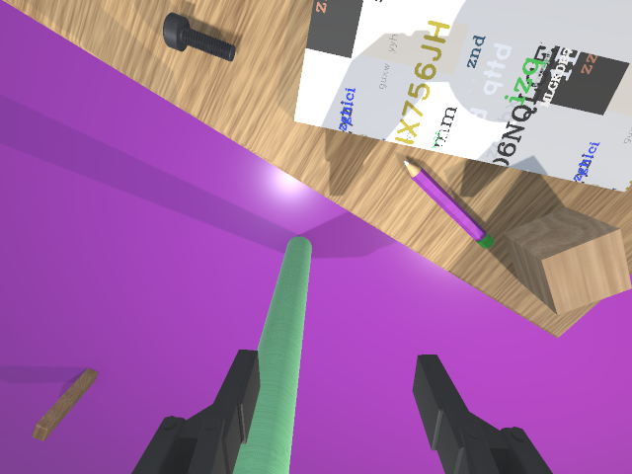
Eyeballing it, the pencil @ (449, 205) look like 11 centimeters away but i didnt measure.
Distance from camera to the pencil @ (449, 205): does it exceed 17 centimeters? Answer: yes
